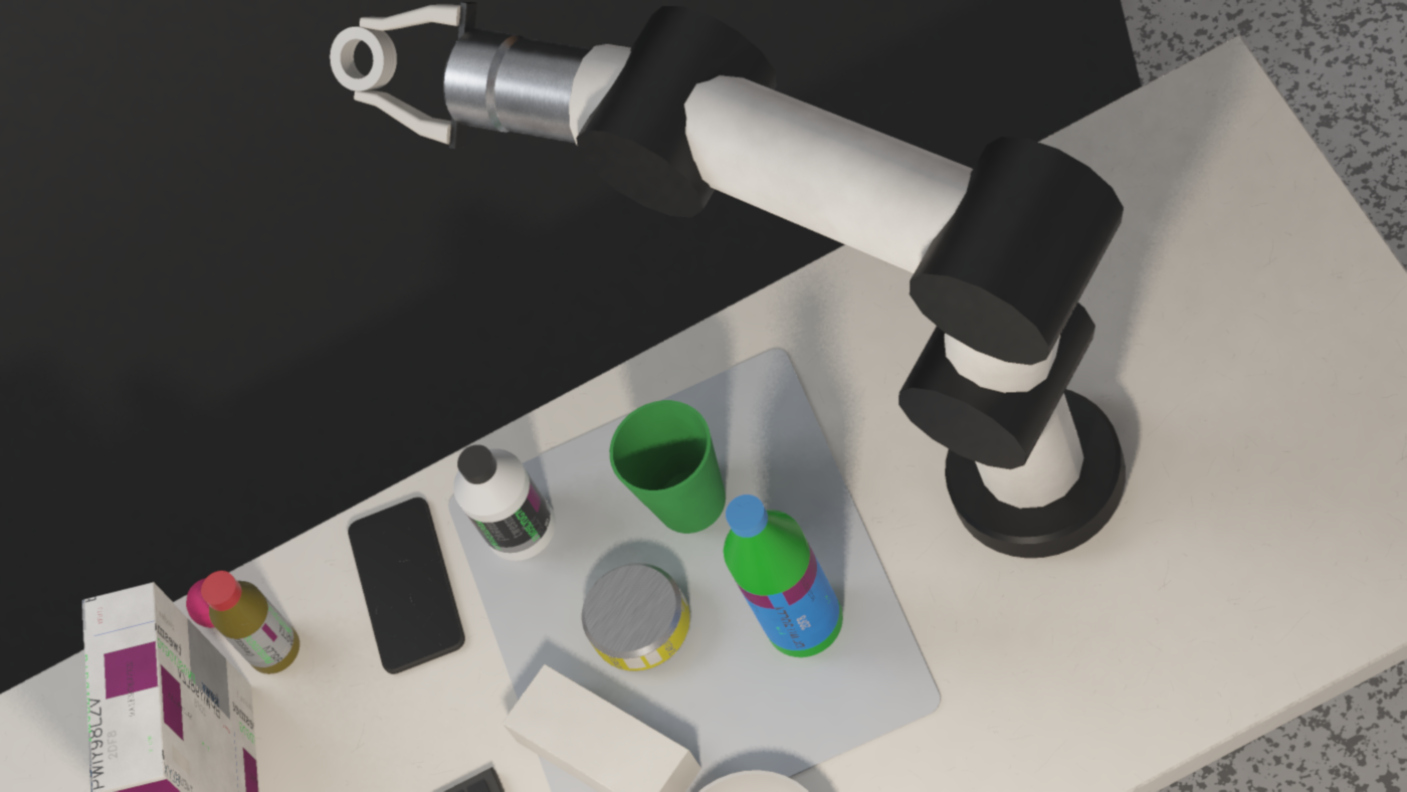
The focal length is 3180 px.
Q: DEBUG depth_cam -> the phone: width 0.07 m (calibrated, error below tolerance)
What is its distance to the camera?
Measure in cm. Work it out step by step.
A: True size ≈ 7.0 cm (from the question)
Edges: (364, 597), (447, 574)
Size in pixels = √((447 − 364)² + (597 − 574)²) = 86 px
Distance from the camera = focal length × true size / size in pixels = 3180 × 7.0 / 86 = 258.8 cm
